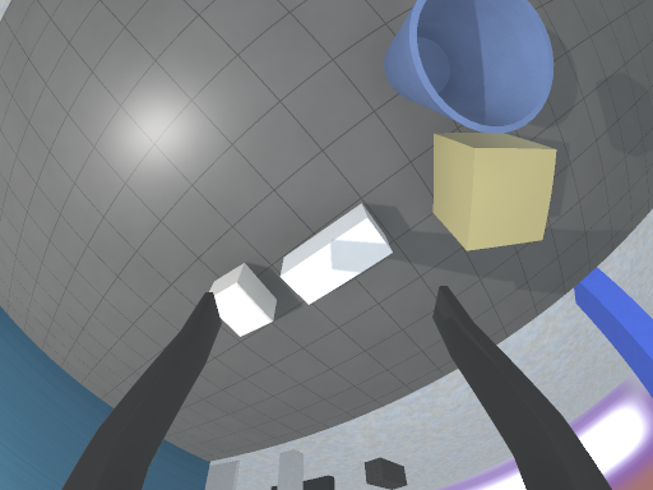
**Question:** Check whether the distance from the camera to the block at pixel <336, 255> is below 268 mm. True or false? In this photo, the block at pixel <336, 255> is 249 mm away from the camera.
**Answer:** True

